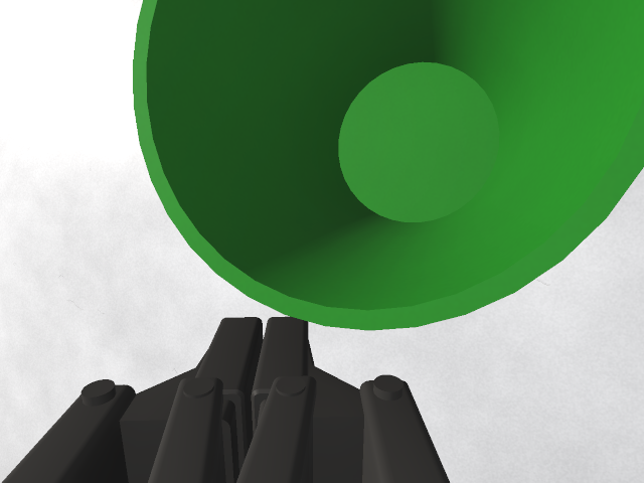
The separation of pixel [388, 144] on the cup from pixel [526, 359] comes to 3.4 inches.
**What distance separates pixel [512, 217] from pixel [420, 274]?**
0.8 inches.

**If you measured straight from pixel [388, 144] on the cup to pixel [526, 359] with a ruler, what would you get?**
3.4 inches.

